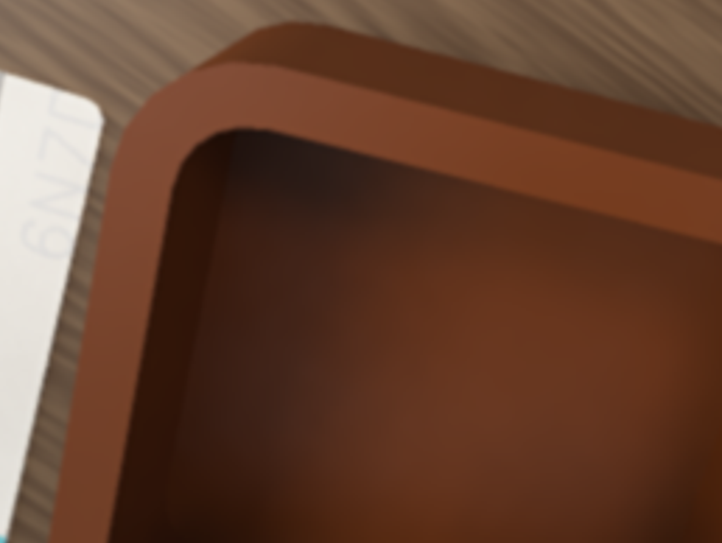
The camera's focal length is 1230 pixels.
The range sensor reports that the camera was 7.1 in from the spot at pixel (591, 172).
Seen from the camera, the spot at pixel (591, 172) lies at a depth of 7.1 in.
